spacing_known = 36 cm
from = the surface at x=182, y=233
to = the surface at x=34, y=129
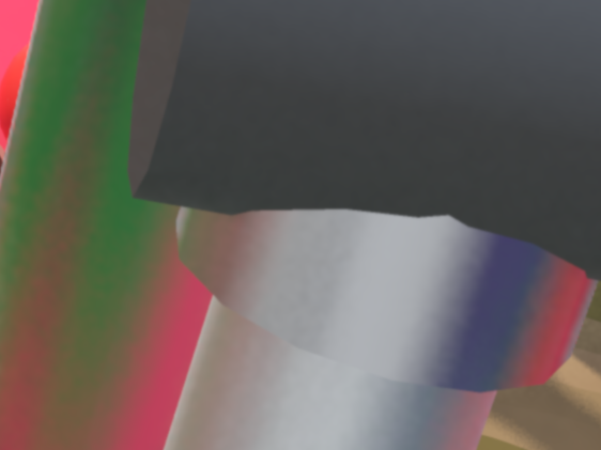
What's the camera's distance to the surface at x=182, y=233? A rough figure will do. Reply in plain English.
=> The depth is 70 cm.
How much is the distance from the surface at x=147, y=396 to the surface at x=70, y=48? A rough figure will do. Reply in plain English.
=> It comes to 14 cm.
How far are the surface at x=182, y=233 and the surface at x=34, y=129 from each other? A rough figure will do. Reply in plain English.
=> Straight line: 36 cm.
